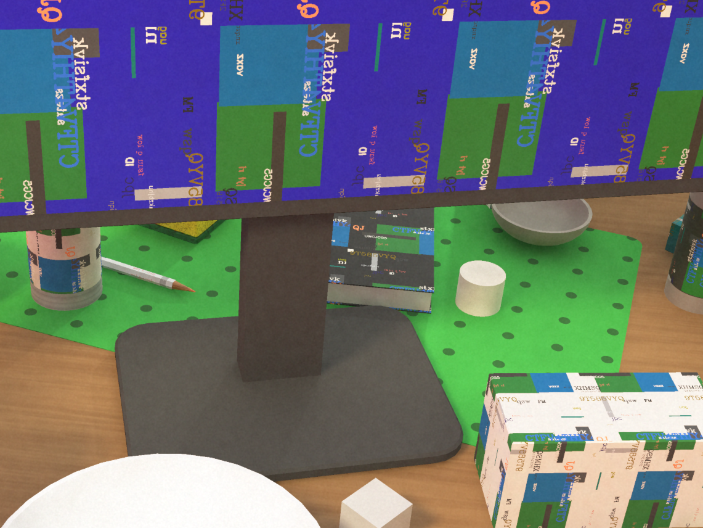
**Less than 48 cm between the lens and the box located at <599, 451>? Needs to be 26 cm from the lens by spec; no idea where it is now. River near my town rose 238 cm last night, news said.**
No

